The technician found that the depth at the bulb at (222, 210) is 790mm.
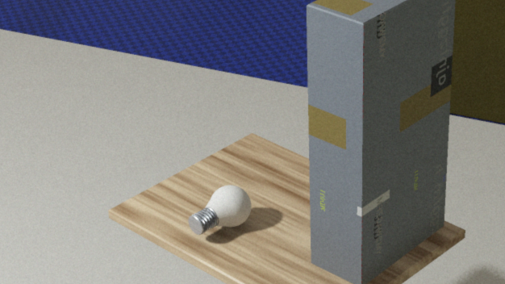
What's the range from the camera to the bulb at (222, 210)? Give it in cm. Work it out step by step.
Distance ≈ 79.0 cm (your figure)
No estimate is needed, so the answer is 79.0 cm.
